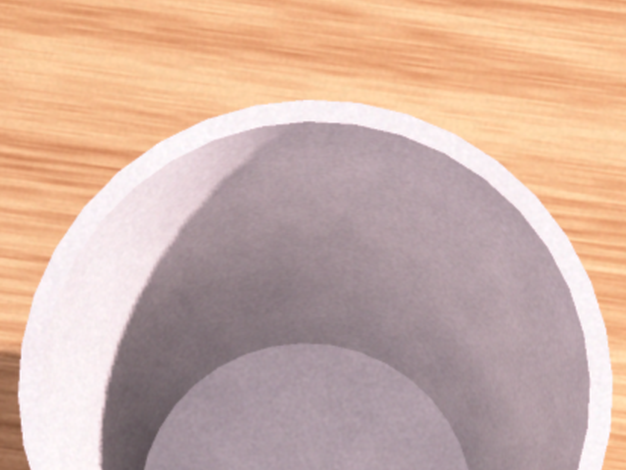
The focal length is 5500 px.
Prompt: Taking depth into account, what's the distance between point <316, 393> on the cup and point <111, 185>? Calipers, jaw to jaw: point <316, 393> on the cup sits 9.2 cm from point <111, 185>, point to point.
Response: You said it's 9.2 cm.

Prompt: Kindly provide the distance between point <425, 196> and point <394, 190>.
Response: I get 0.5 cm.

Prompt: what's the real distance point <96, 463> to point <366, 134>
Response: I get 6.9 cm.

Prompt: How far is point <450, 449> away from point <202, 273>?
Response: 5.8 cm

